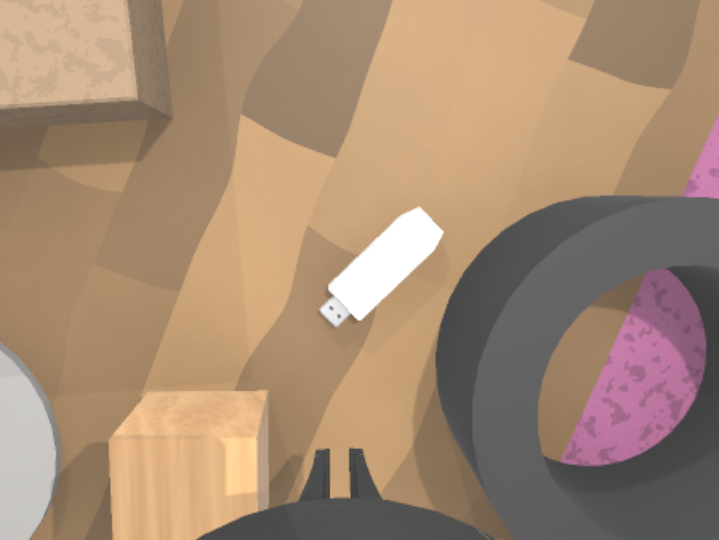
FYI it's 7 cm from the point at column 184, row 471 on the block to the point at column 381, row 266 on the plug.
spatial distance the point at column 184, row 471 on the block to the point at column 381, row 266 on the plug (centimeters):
7
